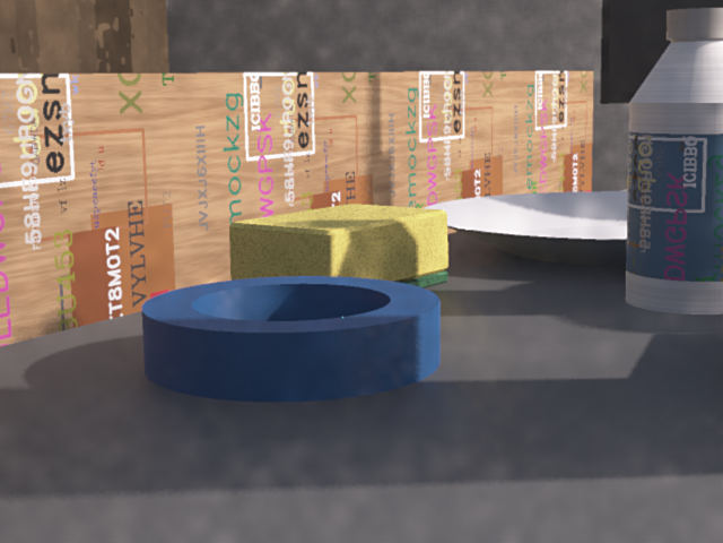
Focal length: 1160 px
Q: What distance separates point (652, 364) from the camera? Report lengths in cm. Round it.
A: 44 cm, roughly.
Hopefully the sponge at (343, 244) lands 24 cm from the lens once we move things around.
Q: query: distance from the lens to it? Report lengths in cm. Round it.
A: About 54 cm.
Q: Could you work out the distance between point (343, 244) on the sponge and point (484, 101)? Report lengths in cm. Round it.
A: About 111 cm.
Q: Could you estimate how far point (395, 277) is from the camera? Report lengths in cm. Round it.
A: Maybe 58 cm.
